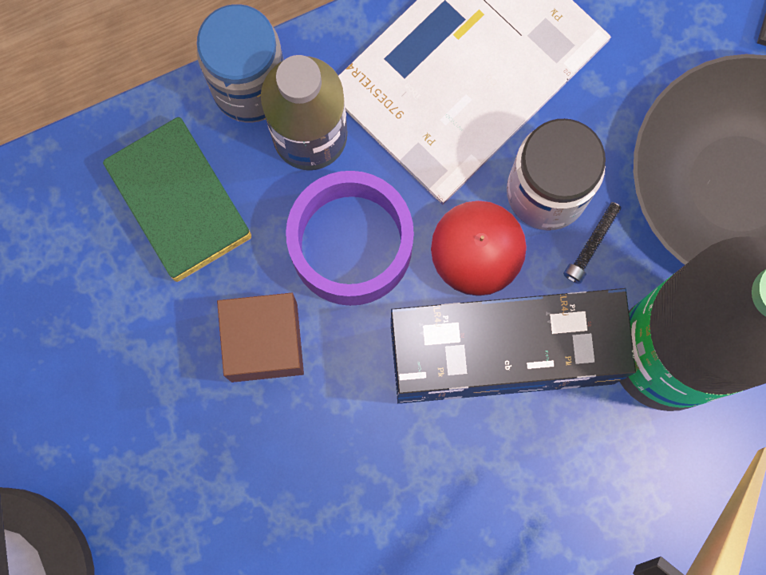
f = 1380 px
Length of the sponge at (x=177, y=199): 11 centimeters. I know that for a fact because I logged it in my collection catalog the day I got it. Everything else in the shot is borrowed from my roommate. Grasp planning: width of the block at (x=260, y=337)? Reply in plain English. 5.8 centimeters
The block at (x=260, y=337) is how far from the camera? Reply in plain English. It's 100.8 centimeters away.
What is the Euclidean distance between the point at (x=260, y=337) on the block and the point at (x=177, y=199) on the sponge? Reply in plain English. 13.3 centimeters
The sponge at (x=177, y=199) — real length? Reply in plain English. 11 centimeters end to end.
